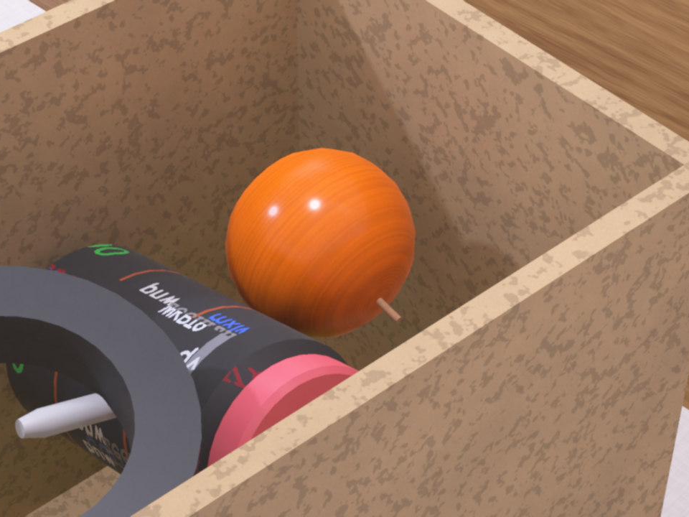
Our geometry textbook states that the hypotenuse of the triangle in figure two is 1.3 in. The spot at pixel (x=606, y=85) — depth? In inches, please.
44.1 in.
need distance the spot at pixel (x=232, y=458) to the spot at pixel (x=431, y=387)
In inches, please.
2.5 in.
